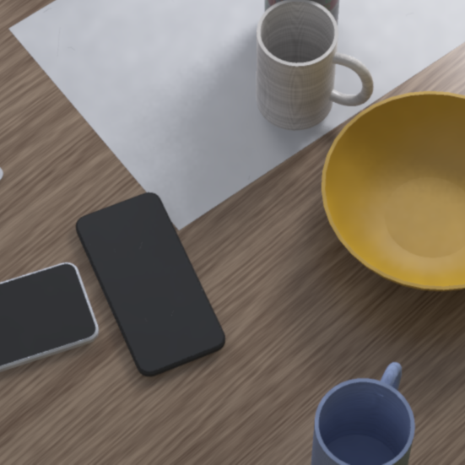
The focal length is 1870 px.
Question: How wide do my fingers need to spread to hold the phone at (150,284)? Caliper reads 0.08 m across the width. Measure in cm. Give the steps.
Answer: Real size = 8.0 cm (your figure)
Answer: 8.0 cm
